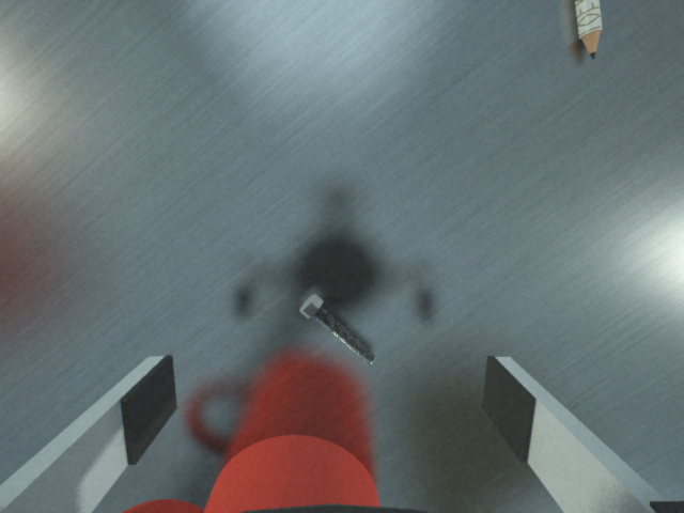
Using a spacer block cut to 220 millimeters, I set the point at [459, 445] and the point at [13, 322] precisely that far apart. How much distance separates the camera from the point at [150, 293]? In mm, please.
Roughly 147 millimetres
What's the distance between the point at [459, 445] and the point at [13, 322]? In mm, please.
220 millimetres
